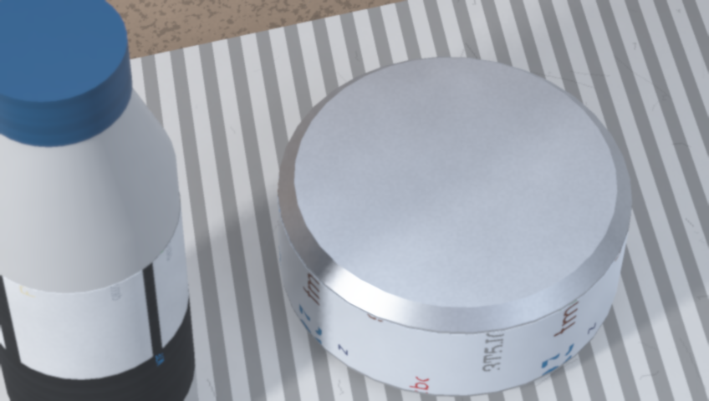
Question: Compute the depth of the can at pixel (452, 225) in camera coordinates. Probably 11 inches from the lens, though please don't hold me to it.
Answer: about 18 inches

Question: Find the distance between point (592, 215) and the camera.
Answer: about 18.1 inches

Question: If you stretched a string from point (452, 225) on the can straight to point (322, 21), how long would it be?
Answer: about 4.3 inches

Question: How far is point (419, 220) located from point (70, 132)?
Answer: about 4.5 inches

